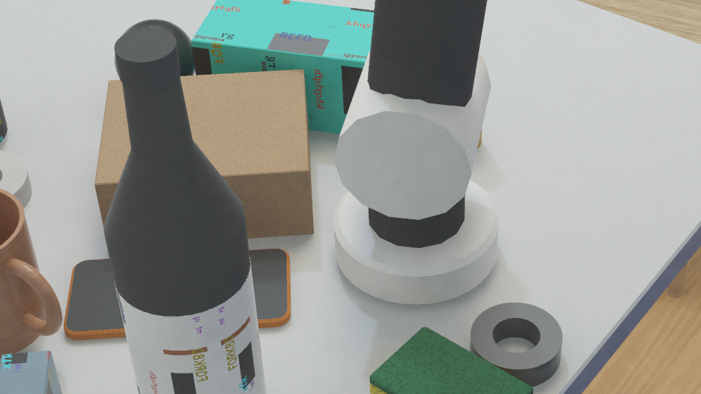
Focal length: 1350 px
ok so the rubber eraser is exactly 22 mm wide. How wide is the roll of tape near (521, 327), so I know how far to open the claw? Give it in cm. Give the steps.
Distance from the camera ≈ 90.2 cm
Edges: (479, 315), (560, 361)
Size in the image = √((560 − 479)² + (361 − 315)²) = 93 px
Actual size = distance from the camera × size in the image / focal length = 90.2 × 93 / 1350 = 6.2 cm
